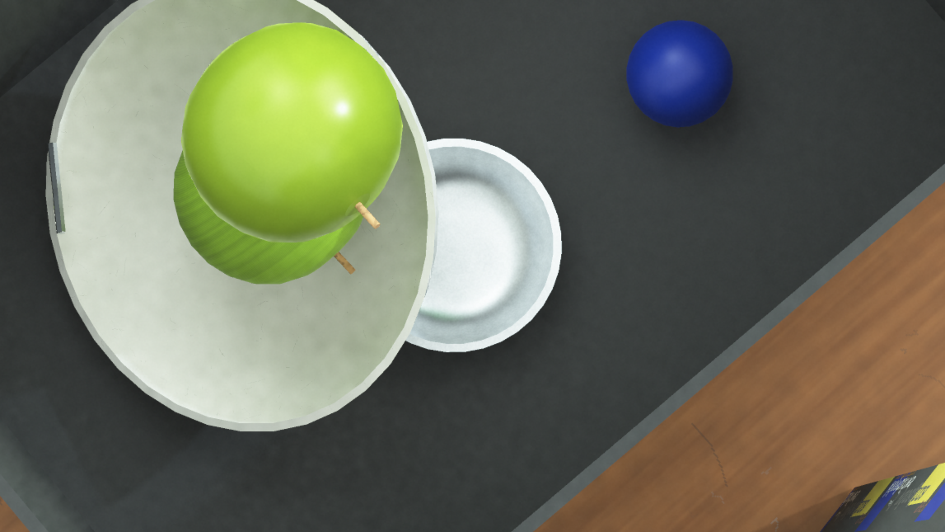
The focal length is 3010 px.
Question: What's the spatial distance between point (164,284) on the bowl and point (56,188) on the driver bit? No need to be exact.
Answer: approx 6 centimeters

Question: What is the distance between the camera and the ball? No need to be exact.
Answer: Approximately 111 centimeters.

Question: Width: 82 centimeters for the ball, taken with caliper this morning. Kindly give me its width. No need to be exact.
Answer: I think there's been a mix-up: it looks like 4 centimeters, not 82 centimeters.

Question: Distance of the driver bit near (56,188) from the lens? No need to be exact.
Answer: About 111 centimeters from the camera.

